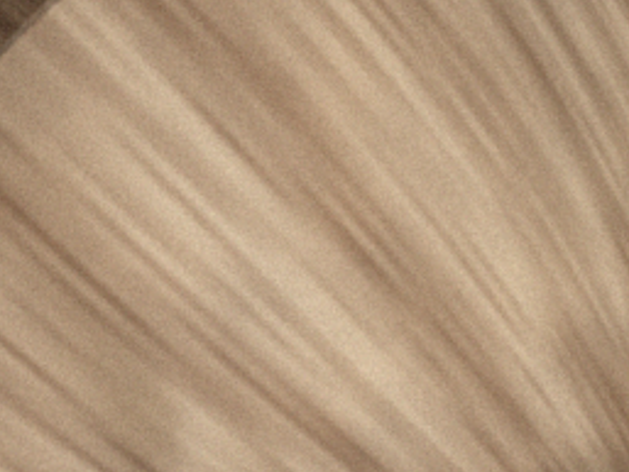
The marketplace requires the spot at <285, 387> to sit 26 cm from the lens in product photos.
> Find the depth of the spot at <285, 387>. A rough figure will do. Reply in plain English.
Close to 11 cm.
